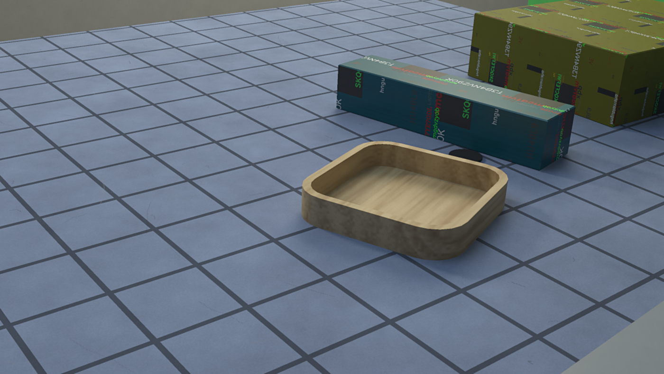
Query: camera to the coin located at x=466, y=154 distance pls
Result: 586 millimeters.
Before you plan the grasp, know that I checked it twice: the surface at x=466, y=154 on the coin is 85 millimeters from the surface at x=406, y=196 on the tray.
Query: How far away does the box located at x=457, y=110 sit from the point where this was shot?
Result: 555 millimeters.
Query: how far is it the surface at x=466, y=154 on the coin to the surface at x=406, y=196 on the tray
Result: 85 millimeters.
